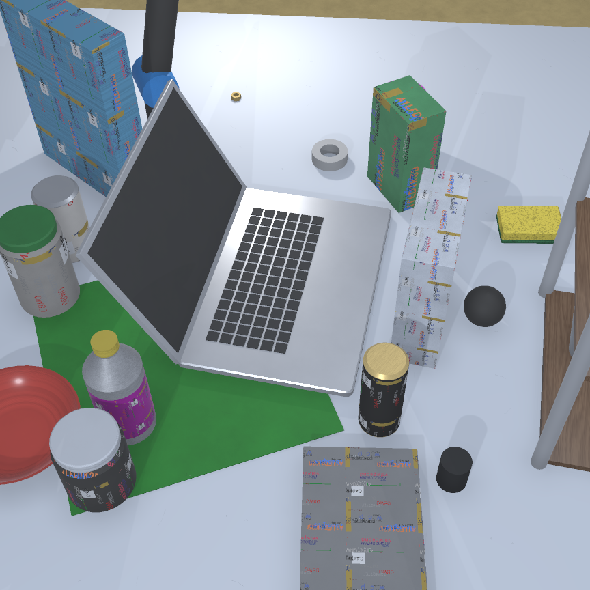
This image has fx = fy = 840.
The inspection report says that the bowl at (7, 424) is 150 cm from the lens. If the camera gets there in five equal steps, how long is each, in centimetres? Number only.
30
